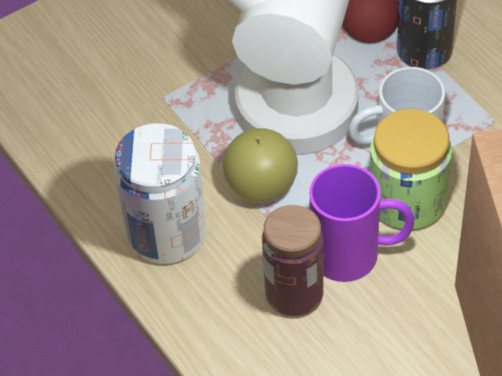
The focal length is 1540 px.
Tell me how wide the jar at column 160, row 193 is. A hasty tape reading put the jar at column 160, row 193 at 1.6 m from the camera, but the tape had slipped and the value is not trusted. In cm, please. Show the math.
Depth ~ 157.7 cm
Opposite edges: (119, 200), (202, 186)
Size in the image = sqrt((202 - 119)**2 + (200 - 186)**2) = 84 px
Physical size = depth * size in the image / focal length = 157.7 * 84 / 1540 = 8.6 cm
